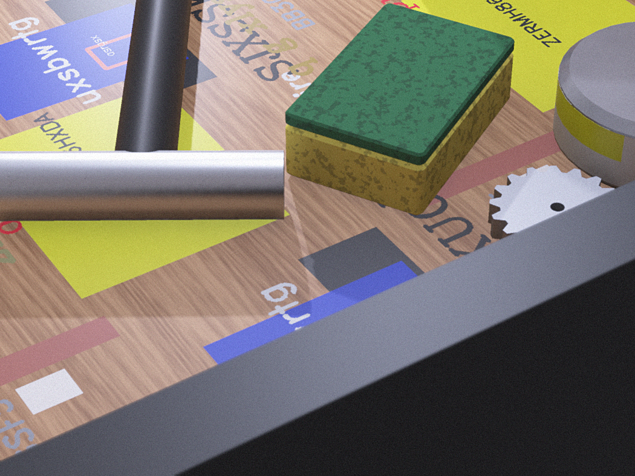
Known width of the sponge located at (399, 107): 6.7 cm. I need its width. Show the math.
Real span = 6.7 cm (as stated)
There's nothing to calculate: the width is 6.7 cm.
